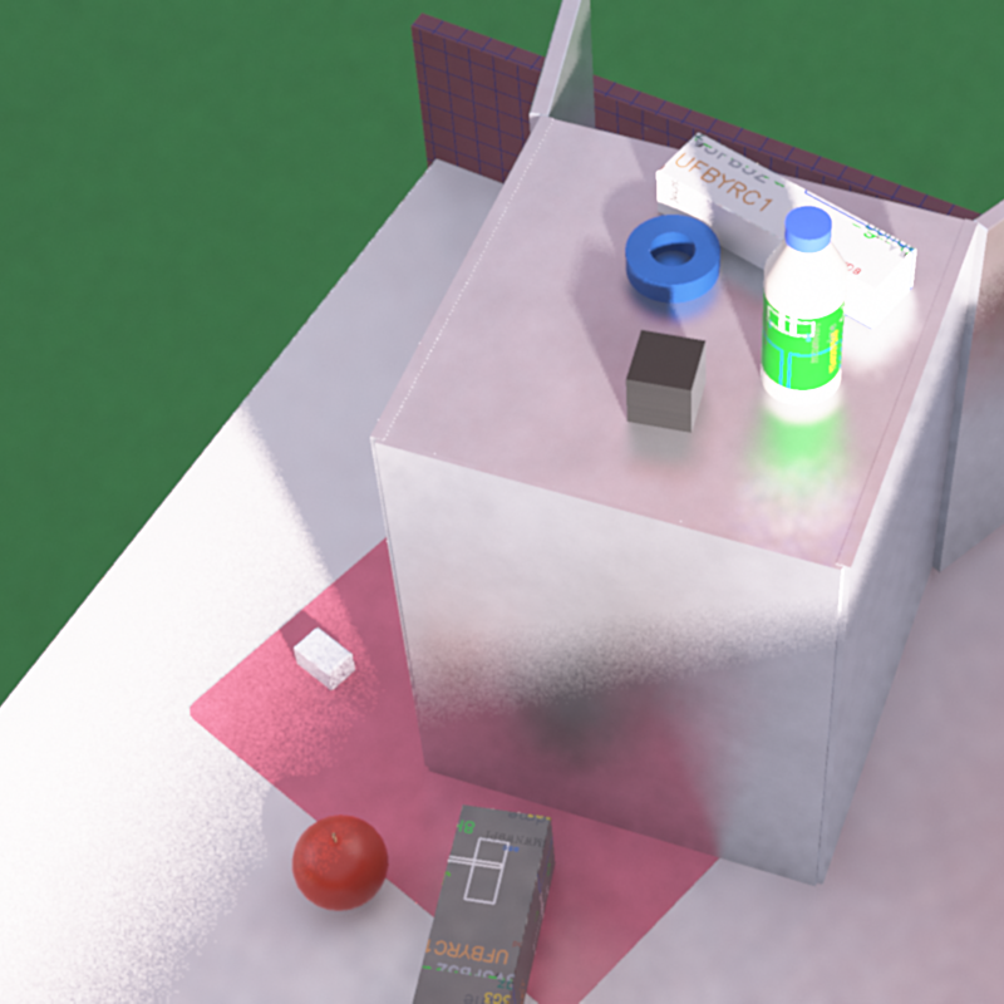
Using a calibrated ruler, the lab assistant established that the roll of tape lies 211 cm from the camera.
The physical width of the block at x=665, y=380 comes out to 6 cm.
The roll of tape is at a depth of 211 cm.
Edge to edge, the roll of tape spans 8 cm.
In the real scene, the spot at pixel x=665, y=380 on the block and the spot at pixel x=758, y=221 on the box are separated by 20 cm, point to point.
